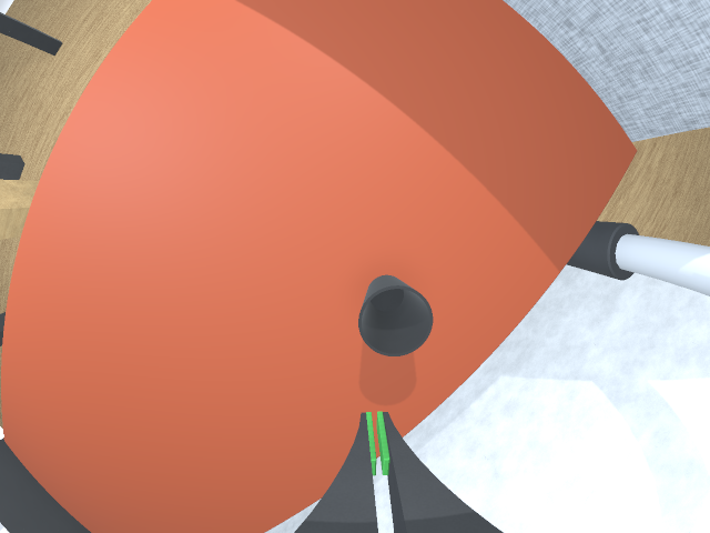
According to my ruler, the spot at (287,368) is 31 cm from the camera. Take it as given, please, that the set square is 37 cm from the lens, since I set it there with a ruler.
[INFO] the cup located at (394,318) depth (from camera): 28 cm
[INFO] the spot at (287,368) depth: 31 cm
